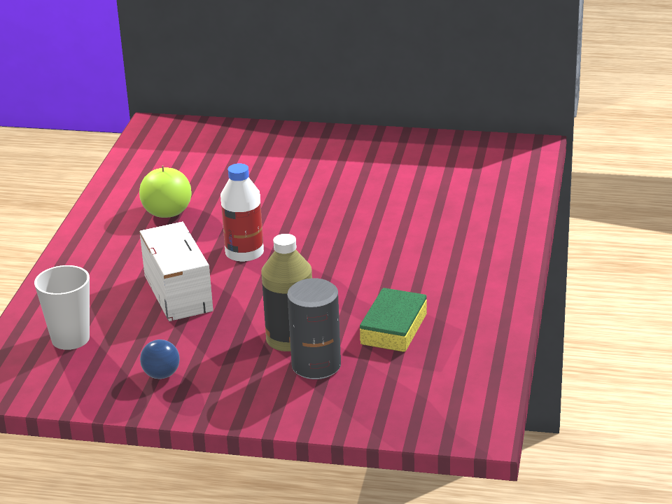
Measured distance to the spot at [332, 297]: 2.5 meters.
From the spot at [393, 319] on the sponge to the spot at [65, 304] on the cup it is 0.54 meters.
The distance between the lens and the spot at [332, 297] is 2.5 meters.
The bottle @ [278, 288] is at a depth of 2.57 meters.
